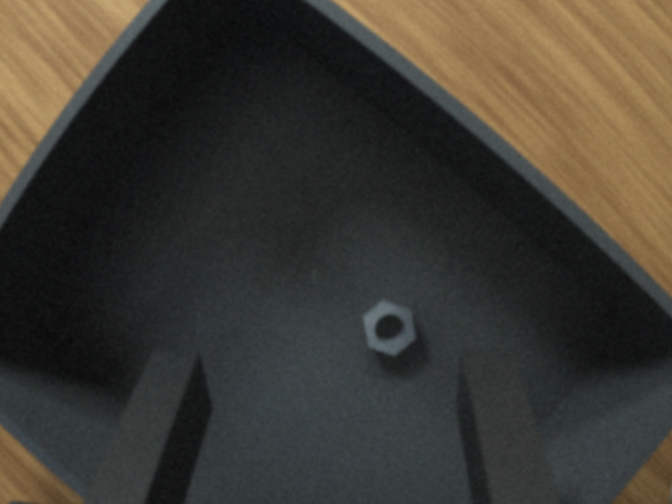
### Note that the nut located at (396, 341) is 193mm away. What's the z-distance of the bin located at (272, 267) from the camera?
200mm.

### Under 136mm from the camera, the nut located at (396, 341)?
No.

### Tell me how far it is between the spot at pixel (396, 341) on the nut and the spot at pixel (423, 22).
114mm.

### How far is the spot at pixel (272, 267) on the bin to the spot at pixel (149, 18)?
95mm.

